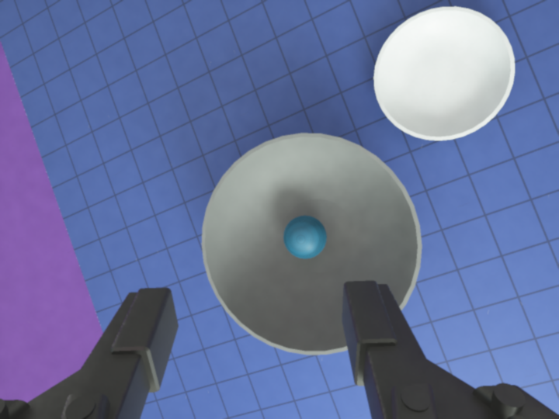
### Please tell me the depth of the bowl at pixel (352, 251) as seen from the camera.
37.8 centimetres.

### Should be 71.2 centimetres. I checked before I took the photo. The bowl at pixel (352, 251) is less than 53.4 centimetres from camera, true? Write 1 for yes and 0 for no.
0

